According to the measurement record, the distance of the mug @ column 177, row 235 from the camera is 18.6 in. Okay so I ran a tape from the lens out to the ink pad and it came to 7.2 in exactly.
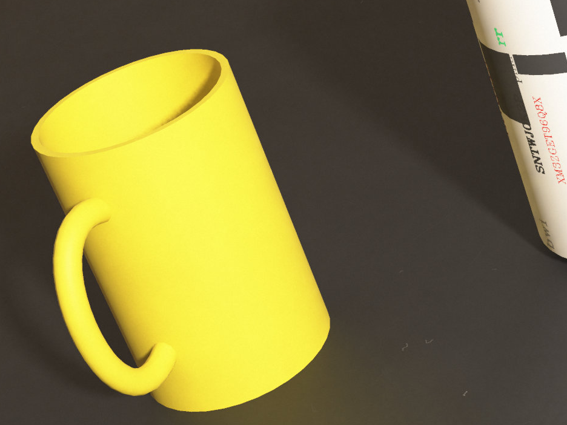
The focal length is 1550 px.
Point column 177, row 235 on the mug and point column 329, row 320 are 3.1 in apart.
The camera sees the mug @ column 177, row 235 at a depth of 18.6 in.
